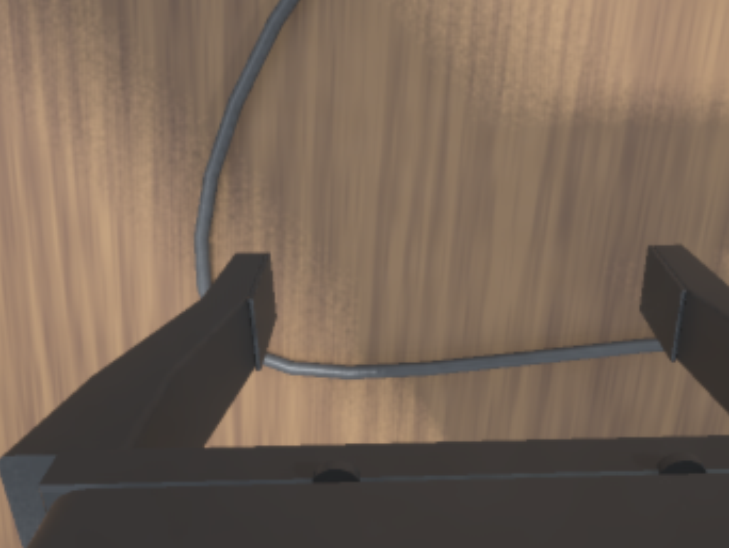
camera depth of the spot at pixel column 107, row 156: 7.8 inches.
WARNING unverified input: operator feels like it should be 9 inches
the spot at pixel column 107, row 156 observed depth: 7.8 inches.
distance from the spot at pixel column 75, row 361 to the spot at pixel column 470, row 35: 5.7 inches.
